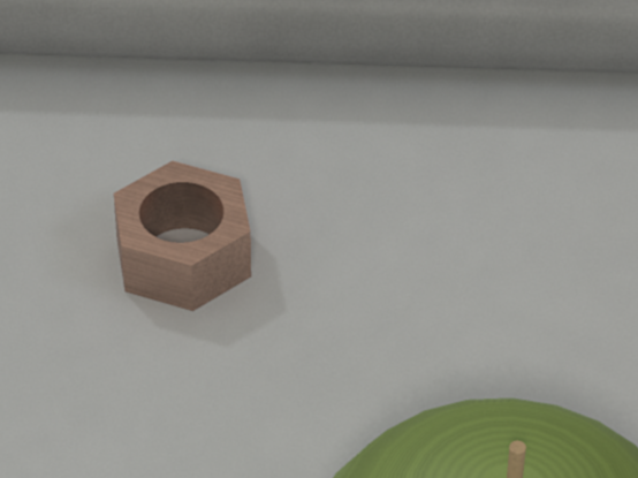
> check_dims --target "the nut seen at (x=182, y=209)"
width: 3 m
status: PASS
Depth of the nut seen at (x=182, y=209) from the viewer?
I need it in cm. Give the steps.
3 m can't be right, so I'll go by the picture.
Actual size ≈ 2.6 cm
Edges: (117, 244), (248, 226)
Apparent size = √((248 − 117)² + (244 − 226)²) = 132 px
Focal length ≈ 2510 px
Depth = focal length × actual size ÷ apparent size = 2510 × 2.6 ÷ 132 = 49.4 cm
